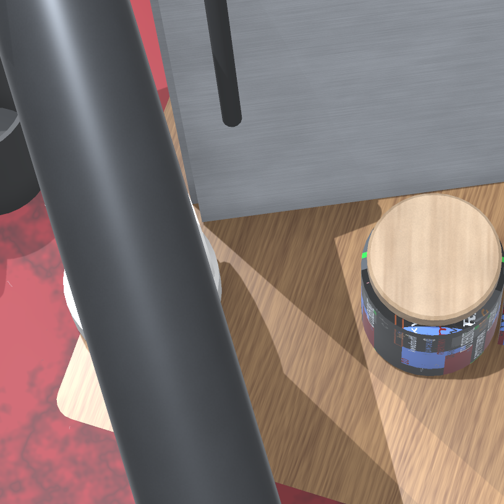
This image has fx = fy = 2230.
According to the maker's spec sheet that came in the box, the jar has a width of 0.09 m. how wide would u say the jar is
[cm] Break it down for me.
Physical size = 9.0 cm (your figure)
No estimate is needed, so the answer is 9.0 cm.
